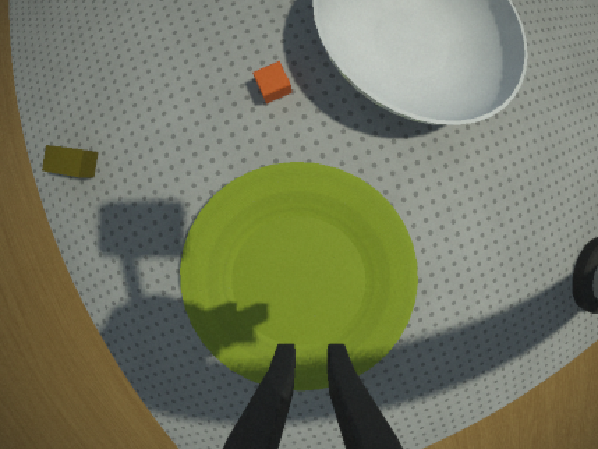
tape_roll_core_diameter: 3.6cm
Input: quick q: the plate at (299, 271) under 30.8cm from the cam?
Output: yes
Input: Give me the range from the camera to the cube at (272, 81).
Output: 23.3cm
